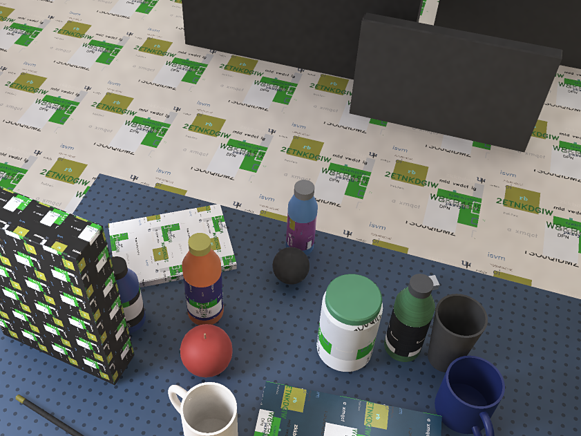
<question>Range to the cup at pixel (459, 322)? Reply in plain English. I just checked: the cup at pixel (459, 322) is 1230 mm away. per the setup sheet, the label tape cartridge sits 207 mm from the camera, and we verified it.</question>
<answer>1230 mm, going by the figure you gave.</answer>
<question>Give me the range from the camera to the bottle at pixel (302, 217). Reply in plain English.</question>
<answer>The depth is 1305 mm.</answer>
